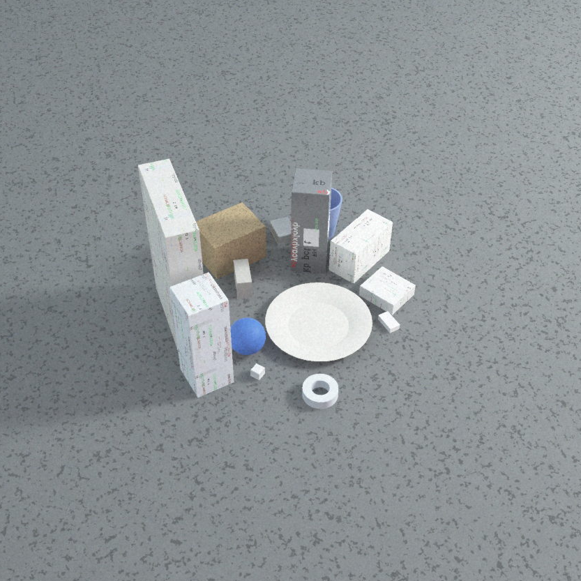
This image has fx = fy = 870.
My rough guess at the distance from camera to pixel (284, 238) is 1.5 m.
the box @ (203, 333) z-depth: 1.39 m
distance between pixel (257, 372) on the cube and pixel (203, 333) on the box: 0.16 m
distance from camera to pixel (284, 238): 1.75 m
